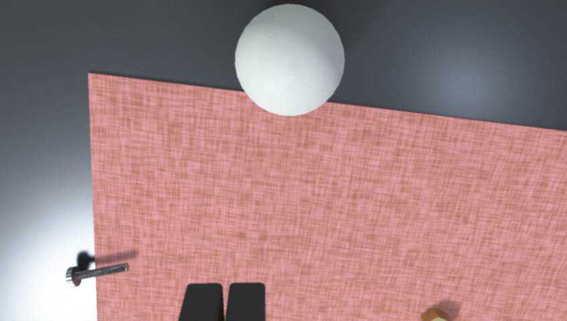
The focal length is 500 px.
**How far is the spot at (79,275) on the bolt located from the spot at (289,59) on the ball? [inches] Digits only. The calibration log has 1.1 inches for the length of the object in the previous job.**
8.6

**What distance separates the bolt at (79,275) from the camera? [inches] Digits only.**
13.3

